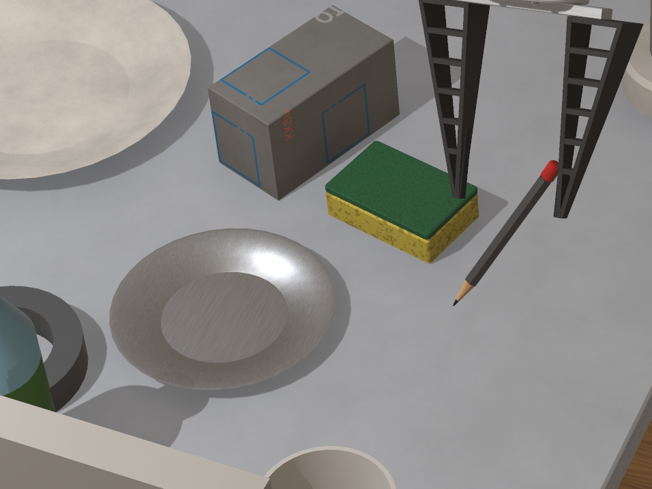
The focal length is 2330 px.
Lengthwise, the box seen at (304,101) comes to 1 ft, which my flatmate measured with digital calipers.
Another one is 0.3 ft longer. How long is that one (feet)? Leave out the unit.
1.3
